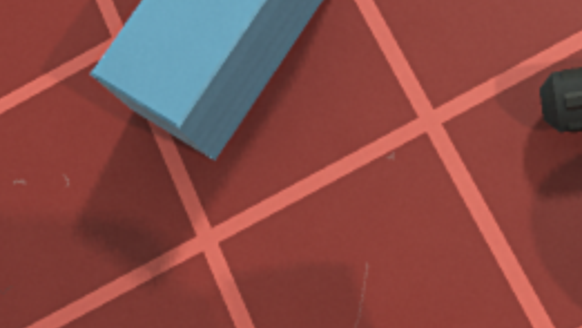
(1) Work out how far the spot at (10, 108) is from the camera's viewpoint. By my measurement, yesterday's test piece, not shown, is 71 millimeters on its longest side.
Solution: Close to 264 millimeters.
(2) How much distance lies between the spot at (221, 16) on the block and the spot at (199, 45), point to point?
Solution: About 8 millimeters, straight-line.
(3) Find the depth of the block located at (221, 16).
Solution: That's 228 millimeters.
